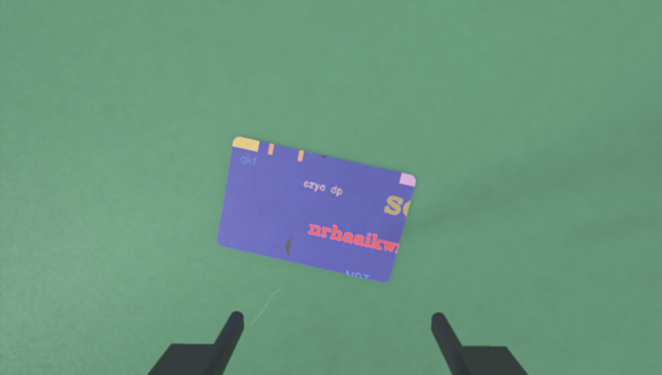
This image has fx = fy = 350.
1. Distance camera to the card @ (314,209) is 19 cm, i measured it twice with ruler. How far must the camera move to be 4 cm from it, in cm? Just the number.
15
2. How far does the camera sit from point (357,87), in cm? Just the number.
17.9
